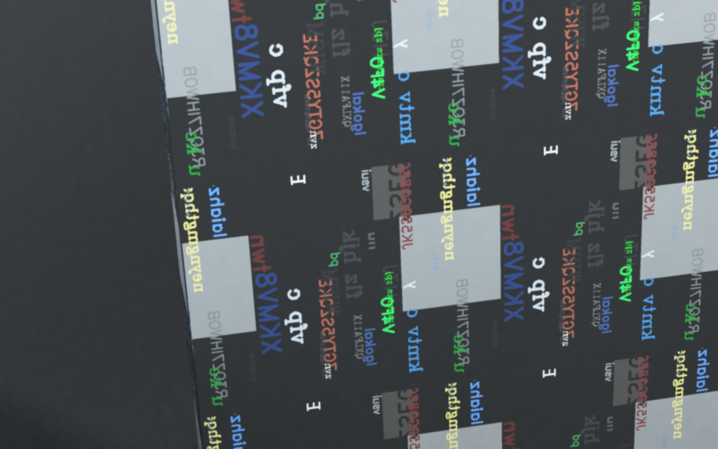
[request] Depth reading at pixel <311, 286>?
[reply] 0.486m
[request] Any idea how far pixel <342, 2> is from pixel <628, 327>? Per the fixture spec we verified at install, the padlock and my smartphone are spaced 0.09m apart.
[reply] 0.158m
